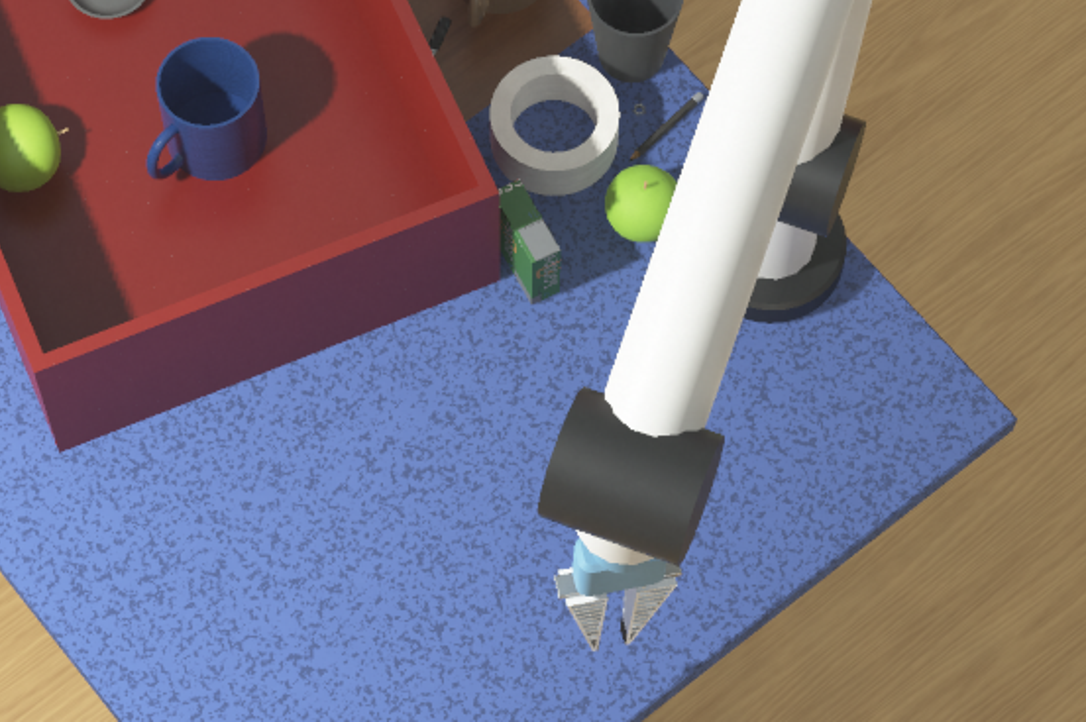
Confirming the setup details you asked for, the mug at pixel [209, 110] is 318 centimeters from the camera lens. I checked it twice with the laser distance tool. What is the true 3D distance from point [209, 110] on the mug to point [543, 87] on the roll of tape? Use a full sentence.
Point [209, 110] on the mug and point [543, 87] on the roll of tape are 31 centimeters apart.

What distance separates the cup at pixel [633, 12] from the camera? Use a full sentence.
The cup at pixel [633, 12] sits 320 centimeters from the camera.

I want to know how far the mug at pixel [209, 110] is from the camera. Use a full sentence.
Seen from the camera, the mug at pixel [209, 110] lies at a depth of 318 centimeters.

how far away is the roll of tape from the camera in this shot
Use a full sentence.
The distance from the camera to the roll of tape is 317 centimeters.

